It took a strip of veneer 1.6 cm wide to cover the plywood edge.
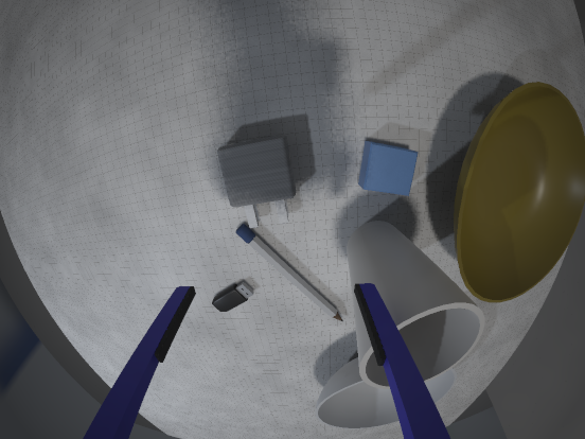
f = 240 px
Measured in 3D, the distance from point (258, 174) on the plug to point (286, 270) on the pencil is 8 cm.
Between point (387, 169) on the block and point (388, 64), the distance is 7 cm.
